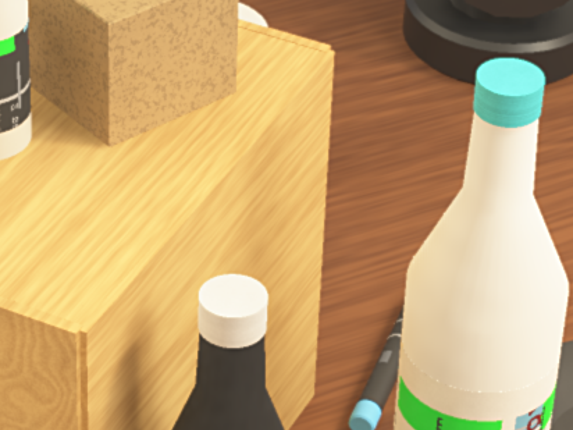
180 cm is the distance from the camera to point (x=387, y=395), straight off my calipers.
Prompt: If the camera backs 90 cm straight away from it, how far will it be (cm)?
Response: 270 cm

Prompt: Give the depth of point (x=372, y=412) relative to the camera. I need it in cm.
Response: 177.7 cm

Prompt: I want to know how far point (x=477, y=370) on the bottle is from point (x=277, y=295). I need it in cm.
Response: 21 cm

